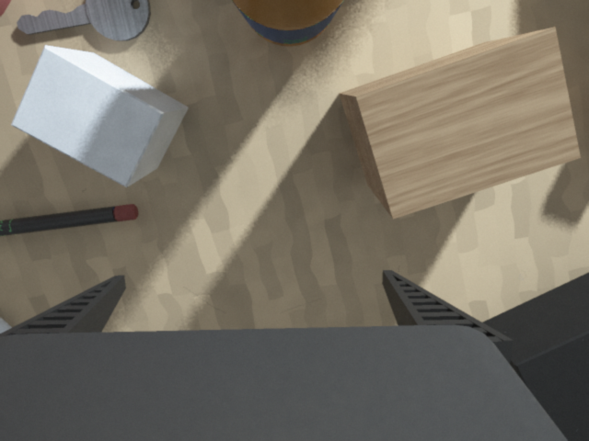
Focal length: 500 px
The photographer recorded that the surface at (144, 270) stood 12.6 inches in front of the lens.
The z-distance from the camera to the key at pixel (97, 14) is 10.8 inches.
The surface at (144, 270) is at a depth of 12.6 inches.
